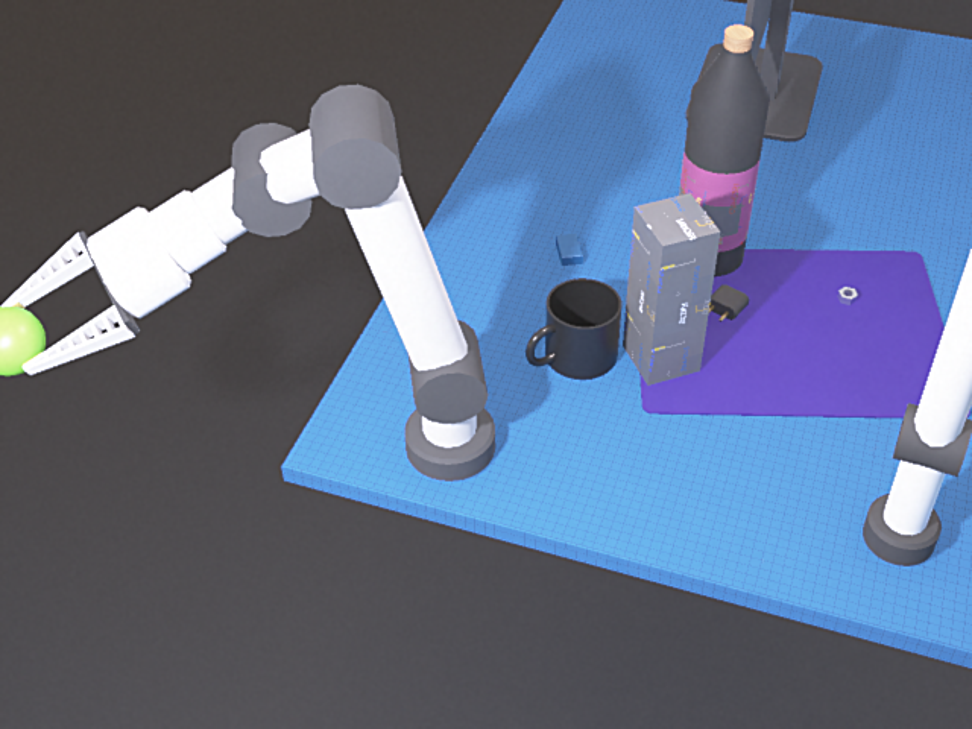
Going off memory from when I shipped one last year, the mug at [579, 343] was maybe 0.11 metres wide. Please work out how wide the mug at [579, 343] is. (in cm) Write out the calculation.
Depth ≈ 142.6 cm
Edge pixels: (546, 315), (618, 342)
Size in the image = √((618 - 546)² + (342 - 315)²) = 77 px
Focal length ≈ 1290 px
True size = depth × size in the image / focal length = 142.6 × 77 / 1290 = 8.5 cm
